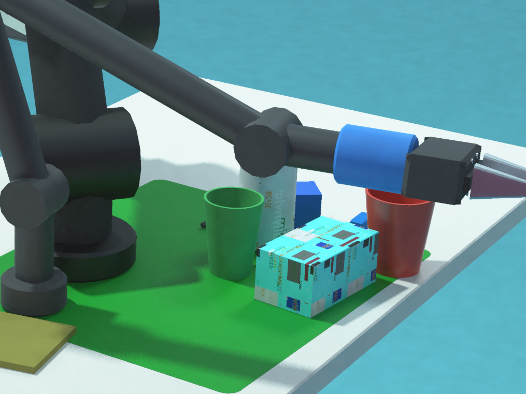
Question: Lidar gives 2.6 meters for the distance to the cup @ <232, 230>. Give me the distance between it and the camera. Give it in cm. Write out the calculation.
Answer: Depth = 260.0 cm (as stated)
So the depth is 260.0 cm.
